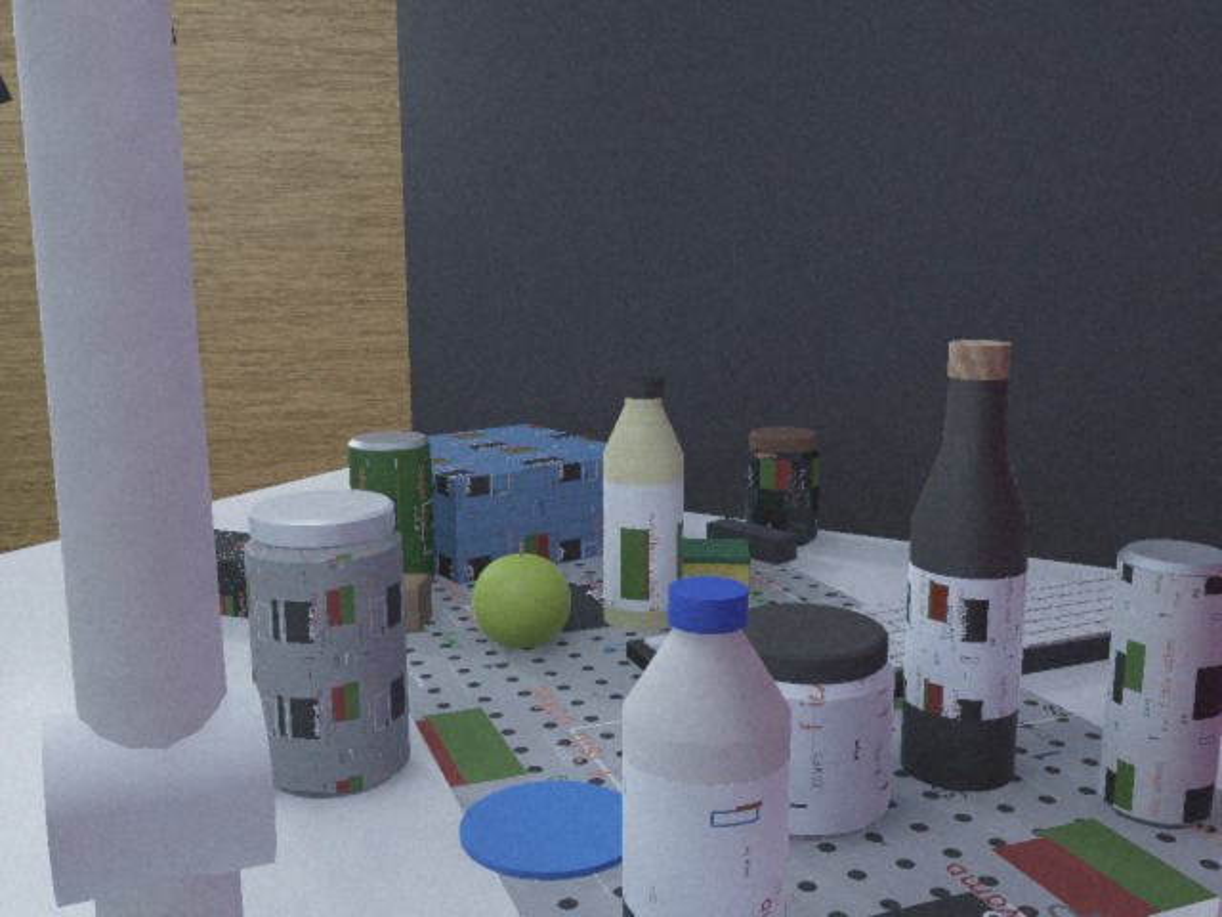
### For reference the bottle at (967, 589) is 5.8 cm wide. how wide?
The answer is 5.8 cm.

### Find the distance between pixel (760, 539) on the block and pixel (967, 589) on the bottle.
It comes to 44.1 cm.

